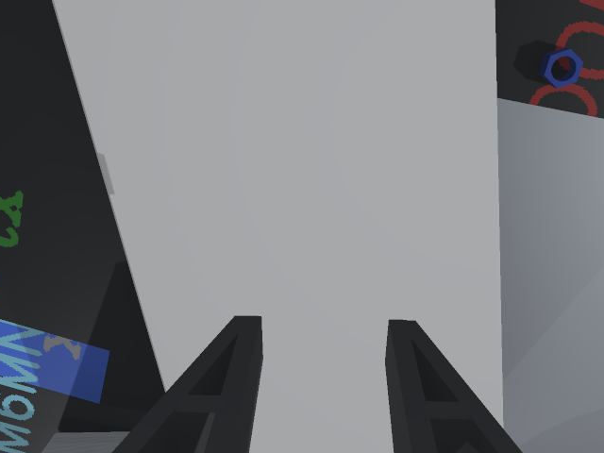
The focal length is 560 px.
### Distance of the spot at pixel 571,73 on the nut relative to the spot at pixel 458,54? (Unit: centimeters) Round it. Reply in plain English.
My estimate is 6 centimeters.

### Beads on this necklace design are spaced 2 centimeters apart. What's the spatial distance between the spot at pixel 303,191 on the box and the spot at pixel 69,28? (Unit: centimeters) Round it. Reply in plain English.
Just about 6 centimeters.

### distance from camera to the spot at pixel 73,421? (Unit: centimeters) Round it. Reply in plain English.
Roughly 23 centimeters.

